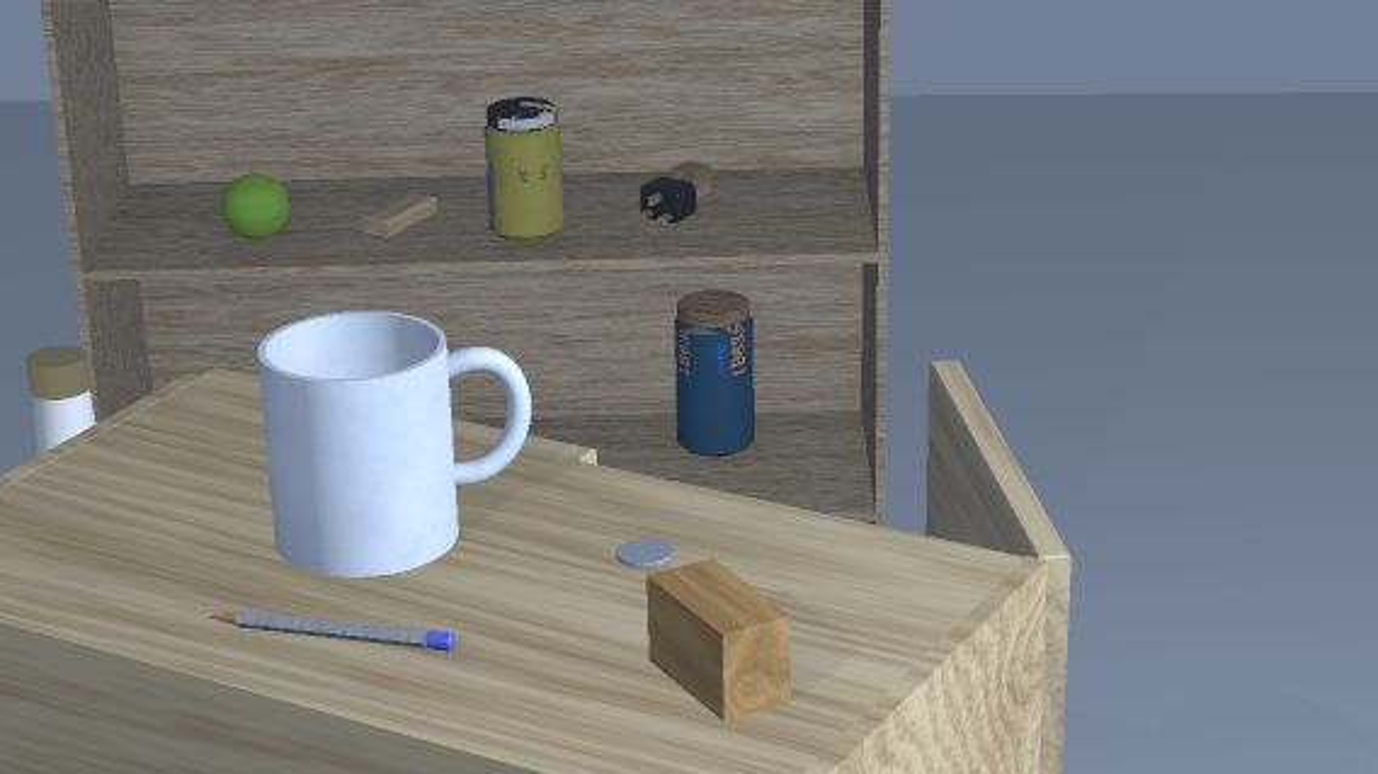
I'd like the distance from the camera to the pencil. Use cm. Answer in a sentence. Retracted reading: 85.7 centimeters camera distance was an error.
In camera coordinates, the pencil has a depth of 112.7 centimeters.
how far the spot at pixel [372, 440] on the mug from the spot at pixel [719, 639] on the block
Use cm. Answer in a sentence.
Measured point to point, the spot at pixel [372, 440] on the mug and the spot at pixel [719, 639] on the block are 18.7 centimeters apart.
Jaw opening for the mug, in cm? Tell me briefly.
Width-wise, the mug comes in at 11.3 centimeters.
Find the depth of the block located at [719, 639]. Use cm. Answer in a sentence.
The distance from the camera to the block located at [719, 639] is 104.8 centimeters.
